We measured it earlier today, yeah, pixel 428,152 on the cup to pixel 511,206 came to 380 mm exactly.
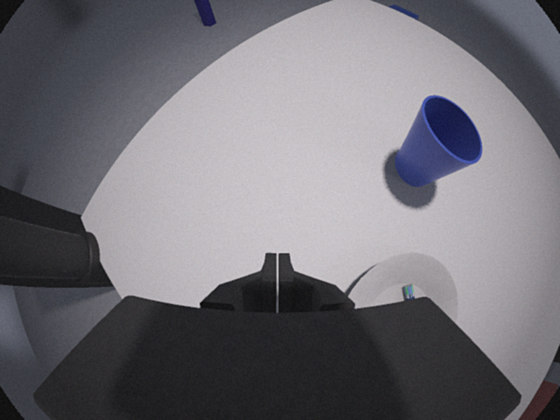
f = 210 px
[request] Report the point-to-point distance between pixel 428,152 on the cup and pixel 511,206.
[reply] 380 mm.
